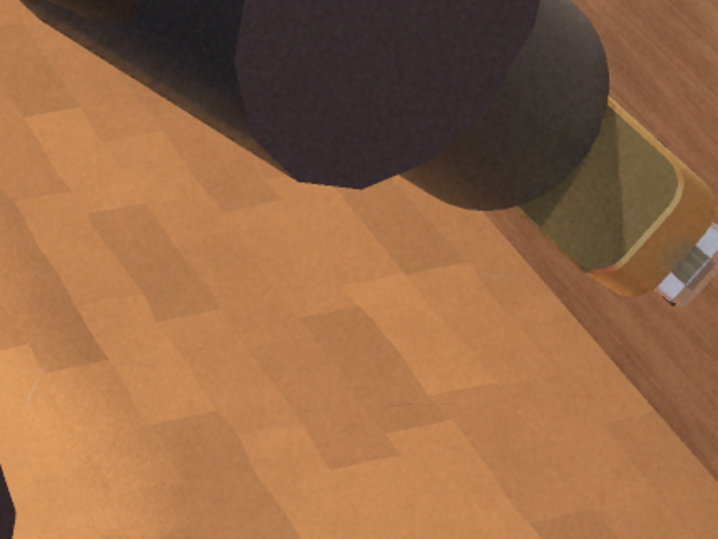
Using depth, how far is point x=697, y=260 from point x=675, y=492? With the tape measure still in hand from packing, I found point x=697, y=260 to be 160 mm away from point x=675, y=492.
160 mm
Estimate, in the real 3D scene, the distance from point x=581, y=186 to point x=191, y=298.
248 mm
